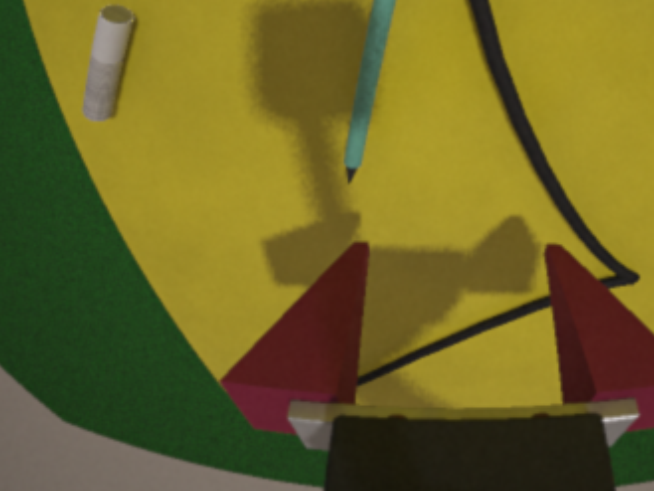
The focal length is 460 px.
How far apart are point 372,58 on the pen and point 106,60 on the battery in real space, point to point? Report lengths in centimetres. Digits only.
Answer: 10.5
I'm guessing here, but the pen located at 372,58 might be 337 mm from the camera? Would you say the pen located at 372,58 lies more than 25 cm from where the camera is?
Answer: No.
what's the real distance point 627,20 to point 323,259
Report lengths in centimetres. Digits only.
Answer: 17.3
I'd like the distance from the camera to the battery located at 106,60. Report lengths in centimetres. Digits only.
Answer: 15.7
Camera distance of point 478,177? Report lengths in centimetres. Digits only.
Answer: 17.6
